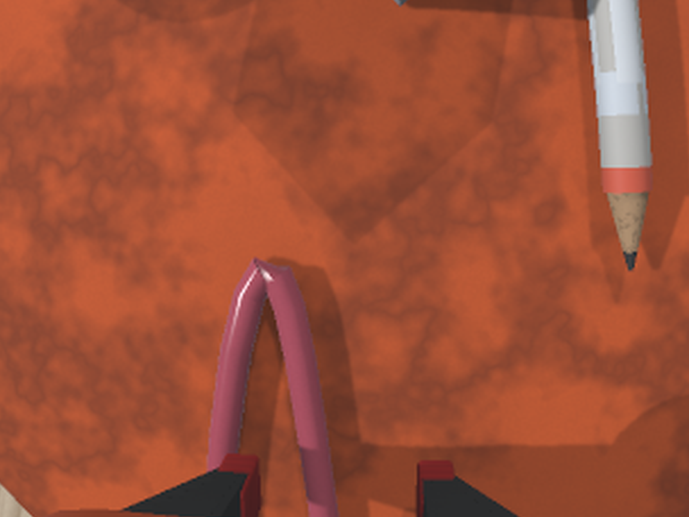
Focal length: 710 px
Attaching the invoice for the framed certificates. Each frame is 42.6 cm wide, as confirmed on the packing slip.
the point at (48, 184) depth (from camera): 15.2 cm
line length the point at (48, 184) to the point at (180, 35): 4.5 cm
